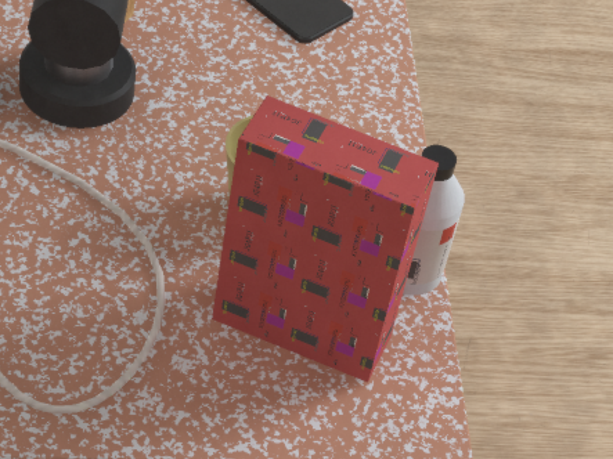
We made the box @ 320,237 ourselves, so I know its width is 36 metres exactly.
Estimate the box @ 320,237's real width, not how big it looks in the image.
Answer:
Roughly 0.15 metres. The 36 metres figure must have the wrong number or unit.
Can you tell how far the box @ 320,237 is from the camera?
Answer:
1.37 metres
